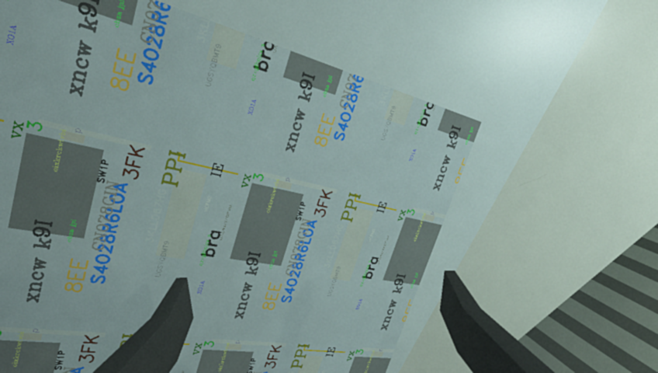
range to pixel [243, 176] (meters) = 0.247
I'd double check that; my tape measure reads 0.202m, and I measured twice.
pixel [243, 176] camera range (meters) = 0.202
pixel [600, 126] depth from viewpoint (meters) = 0.281
